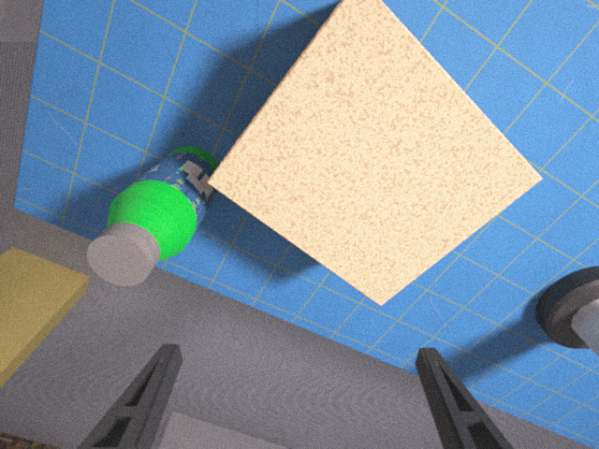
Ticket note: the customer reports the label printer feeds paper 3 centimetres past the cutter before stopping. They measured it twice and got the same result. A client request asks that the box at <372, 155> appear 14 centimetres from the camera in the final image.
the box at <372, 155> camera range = 17 centimetres.
